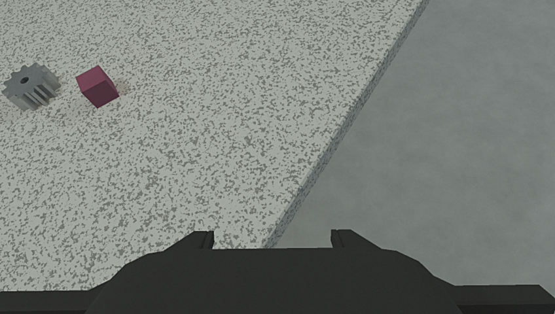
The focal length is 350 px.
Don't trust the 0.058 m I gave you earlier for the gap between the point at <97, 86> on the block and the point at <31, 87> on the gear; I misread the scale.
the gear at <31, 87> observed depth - 0.365 m
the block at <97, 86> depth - 0.346 m
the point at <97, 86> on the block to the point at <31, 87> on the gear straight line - 0.08 m
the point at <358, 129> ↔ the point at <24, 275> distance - 0.973 m
